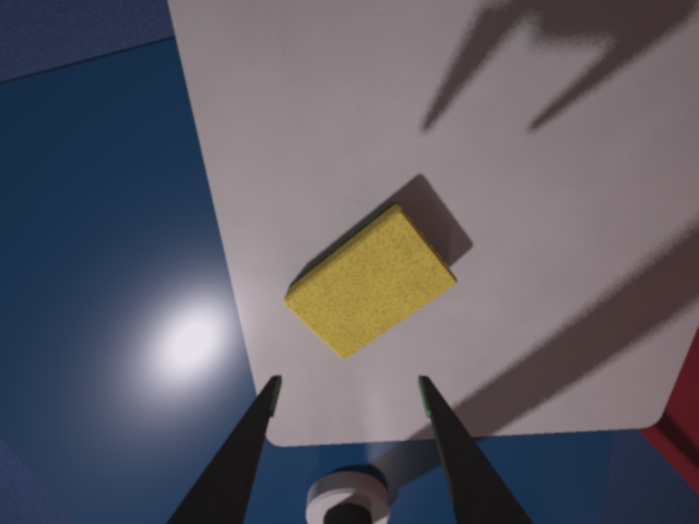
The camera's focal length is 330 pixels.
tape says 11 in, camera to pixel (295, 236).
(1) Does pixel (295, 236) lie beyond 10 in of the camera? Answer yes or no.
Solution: yes
